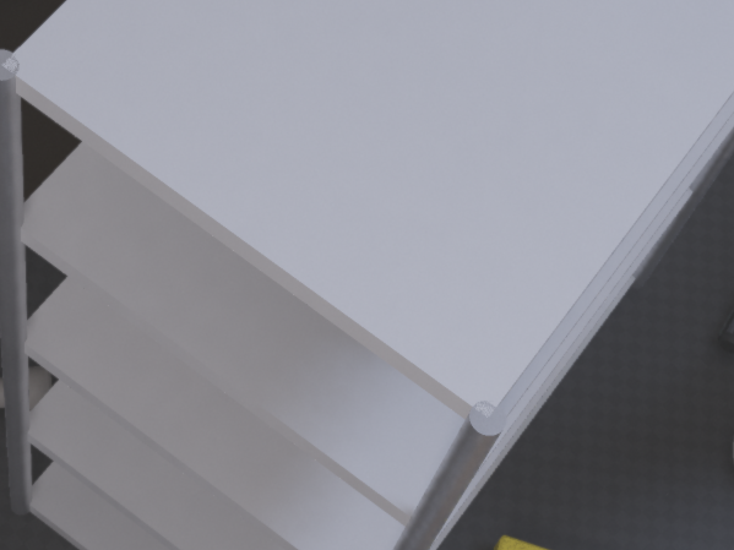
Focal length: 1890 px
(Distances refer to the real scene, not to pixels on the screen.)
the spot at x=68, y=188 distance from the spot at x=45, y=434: 0.27 m
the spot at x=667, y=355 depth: 1.34 m
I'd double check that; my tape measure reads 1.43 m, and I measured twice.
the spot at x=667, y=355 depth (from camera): 1.43 m
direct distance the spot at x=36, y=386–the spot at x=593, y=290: 0.51 m
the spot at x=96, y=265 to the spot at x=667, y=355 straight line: 0.64 m
